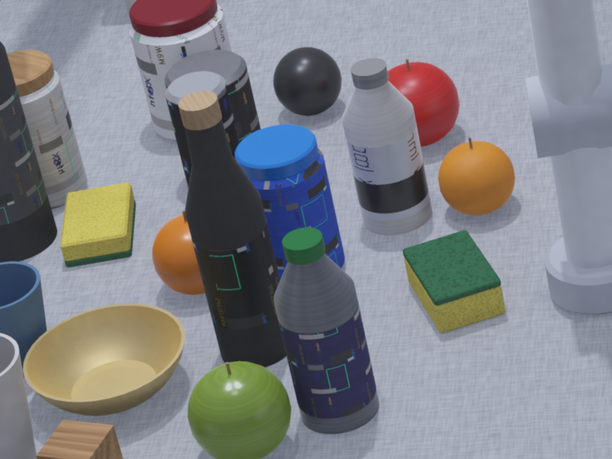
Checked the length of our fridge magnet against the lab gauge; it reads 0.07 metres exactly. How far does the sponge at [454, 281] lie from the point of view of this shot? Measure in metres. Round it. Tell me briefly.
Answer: 1.9 metres or so.
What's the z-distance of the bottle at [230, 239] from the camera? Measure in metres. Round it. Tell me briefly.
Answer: The camera is 1.8 metres from the bottle at [230, 239].
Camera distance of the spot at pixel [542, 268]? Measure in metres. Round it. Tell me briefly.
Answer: The depth is 1.9 metres.
